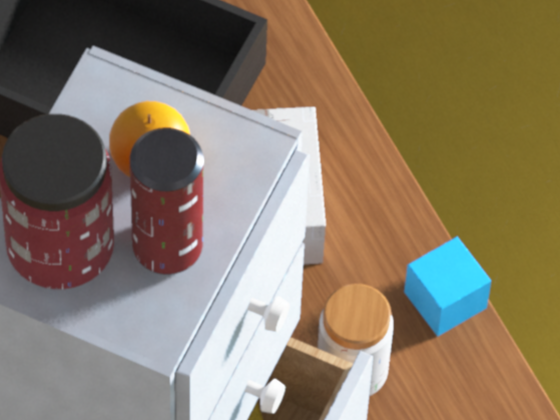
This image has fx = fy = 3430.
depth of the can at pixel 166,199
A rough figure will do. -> Roughly 2.5m
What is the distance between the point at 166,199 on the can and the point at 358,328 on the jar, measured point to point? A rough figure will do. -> Roughly 0.5m
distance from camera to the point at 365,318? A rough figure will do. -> Roughly 2.9m
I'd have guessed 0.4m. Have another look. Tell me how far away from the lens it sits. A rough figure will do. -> Roughly 2.9m
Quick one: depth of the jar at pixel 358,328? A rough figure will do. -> Roughly 2.9m
